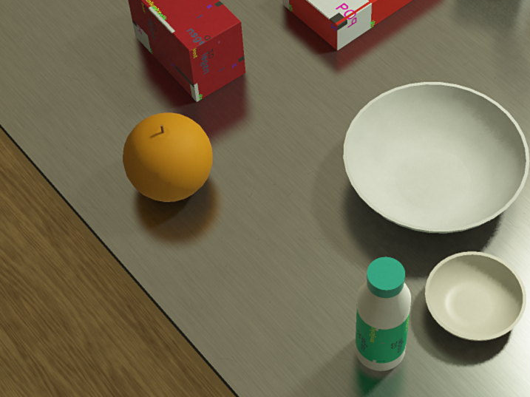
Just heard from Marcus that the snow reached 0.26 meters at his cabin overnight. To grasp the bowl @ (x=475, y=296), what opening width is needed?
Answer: Somewhere near 0.088 meters.
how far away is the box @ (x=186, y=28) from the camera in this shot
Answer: 1.136 meters.
